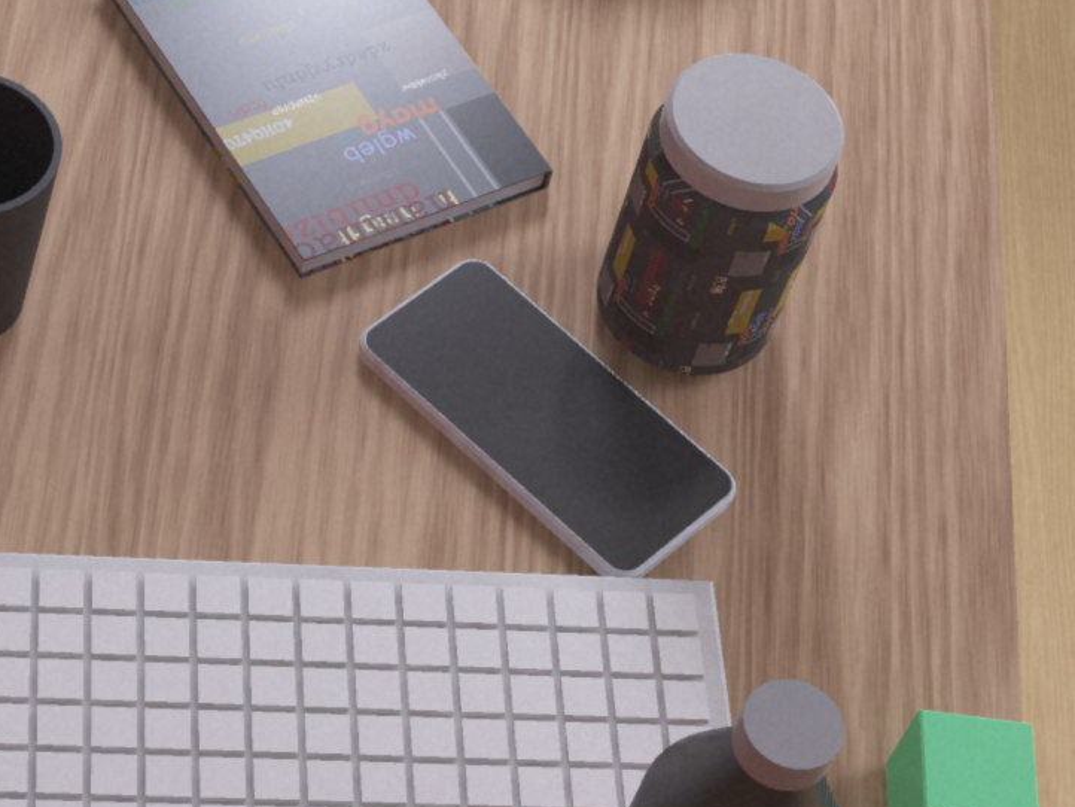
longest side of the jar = 127 mm.
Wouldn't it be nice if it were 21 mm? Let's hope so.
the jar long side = 127 mm.
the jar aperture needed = 72 mm.
